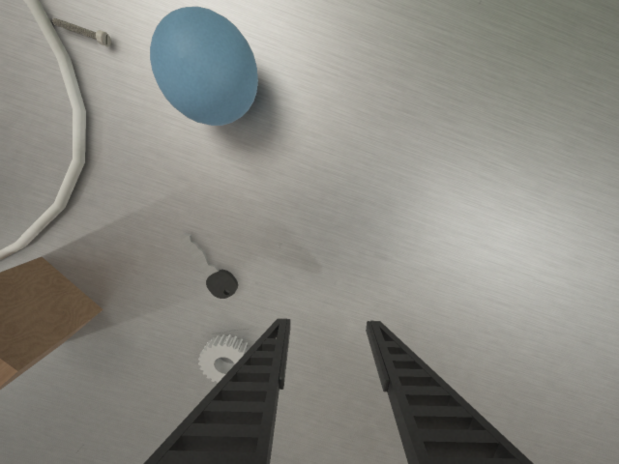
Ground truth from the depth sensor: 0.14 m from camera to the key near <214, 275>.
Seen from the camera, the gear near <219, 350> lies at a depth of 0.15 m.
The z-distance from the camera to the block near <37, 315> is 0.13 m.
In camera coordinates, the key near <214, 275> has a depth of 0.14 m.
